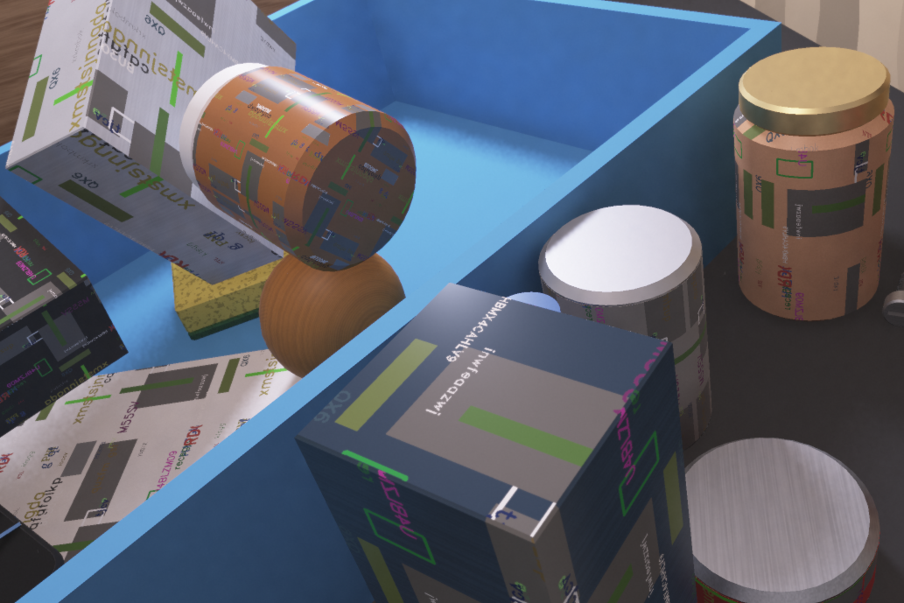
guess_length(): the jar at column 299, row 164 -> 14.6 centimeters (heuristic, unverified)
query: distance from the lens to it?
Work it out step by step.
True size ≈ 12.4 cm
Edges: (186, 109), (404, 218)
Size in pixels = √((404 − 186)² + (218 − 109)²) = 244 px
Focal length ≈ 870 px
Distance from the camera = focal length × true size / size in pixels = 870 × 12.4 / 244 = 44.2 cm
